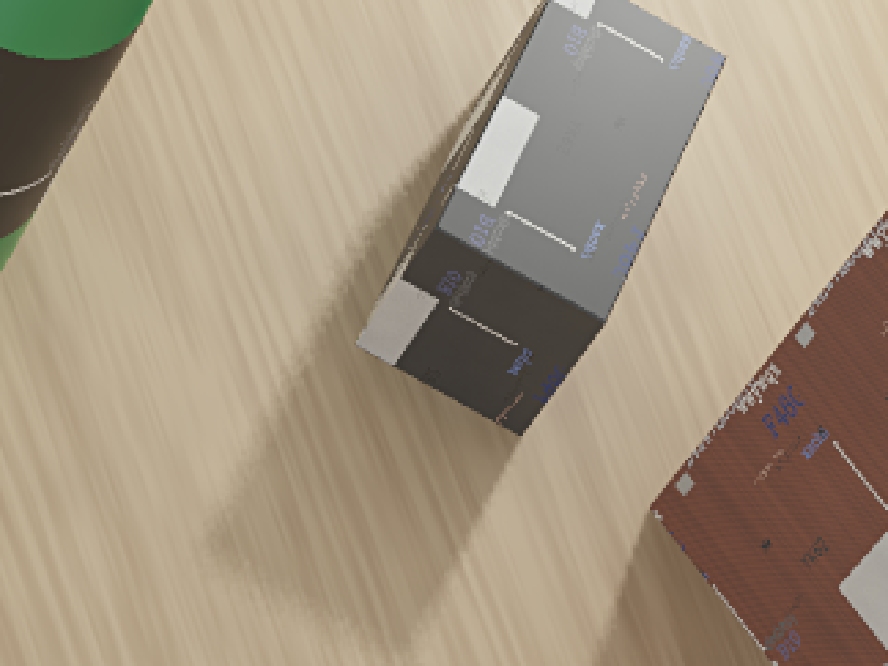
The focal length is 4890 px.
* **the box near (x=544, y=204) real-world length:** 0.15 m.
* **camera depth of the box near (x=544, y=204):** 1.6 m.
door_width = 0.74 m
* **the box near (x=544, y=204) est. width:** 0.07 m.
